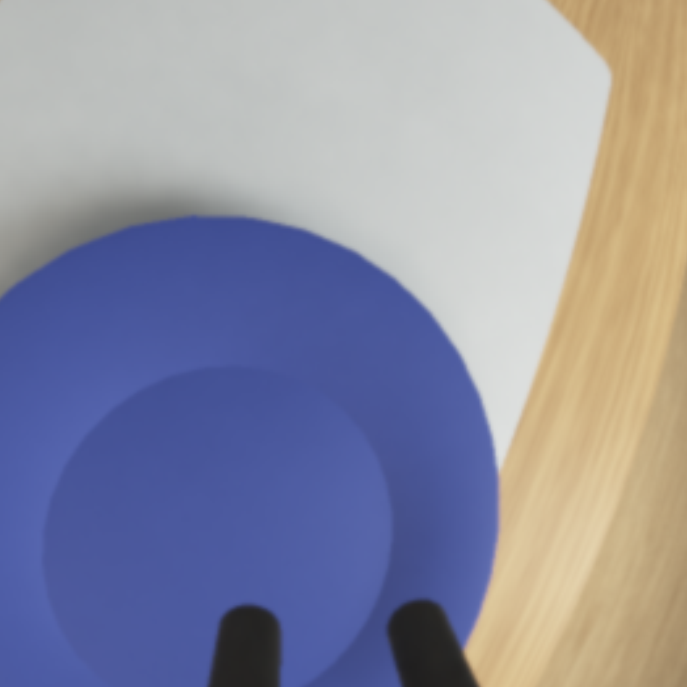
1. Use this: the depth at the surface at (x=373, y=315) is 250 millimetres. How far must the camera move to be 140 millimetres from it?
110 millimetres.
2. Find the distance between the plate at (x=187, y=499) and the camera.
216 millimetres.
